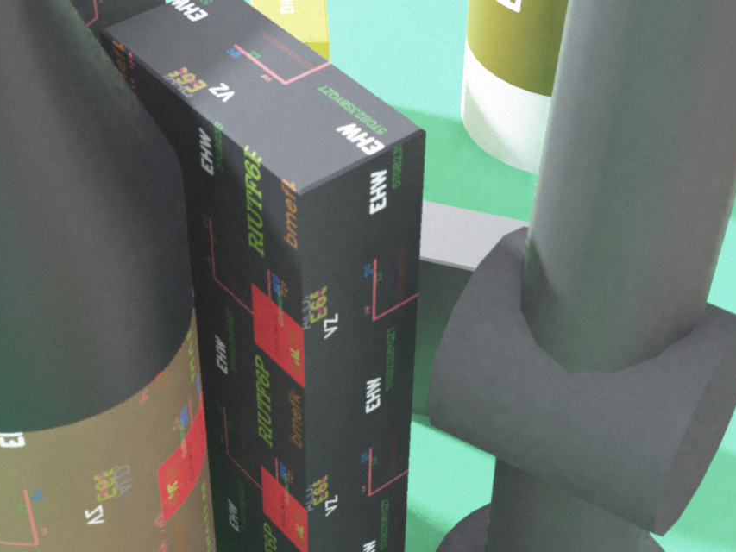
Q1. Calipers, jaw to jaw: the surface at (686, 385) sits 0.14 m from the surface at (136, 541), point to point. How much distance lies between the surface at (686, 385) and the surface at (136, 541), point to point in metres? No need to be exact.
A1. 0.14 m.

